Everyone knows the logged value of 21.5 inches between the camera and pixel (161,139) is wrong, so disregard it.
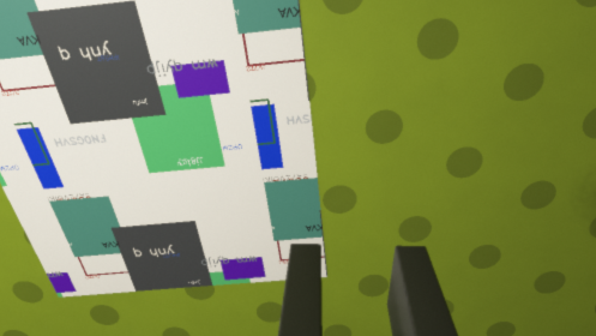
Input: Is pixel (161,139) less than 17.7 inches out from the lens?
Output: yes
